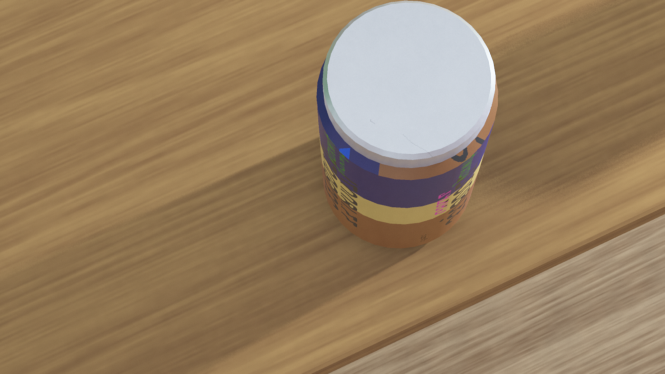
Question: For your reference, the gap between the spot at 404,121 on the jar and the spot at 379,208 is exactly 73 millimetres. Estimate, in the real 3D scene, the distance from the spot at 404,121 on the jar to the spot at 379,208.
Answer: 73 millimetres.

